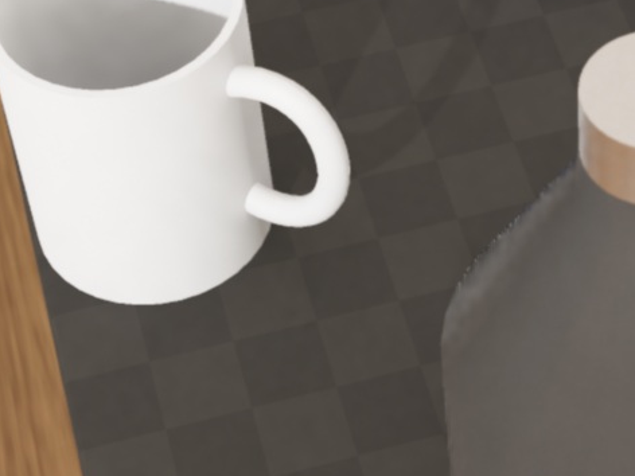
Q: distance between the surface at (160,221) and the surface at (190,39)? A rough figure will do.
7 cm

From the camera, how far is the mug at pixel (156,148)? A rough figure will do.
77 cm

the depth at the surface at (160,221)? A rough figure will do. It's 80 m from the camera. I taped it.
Roughly 80 cm. The 80 m figure must have the wrong number or unit.

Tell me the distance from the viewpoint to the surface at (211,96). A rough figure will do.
77 cm

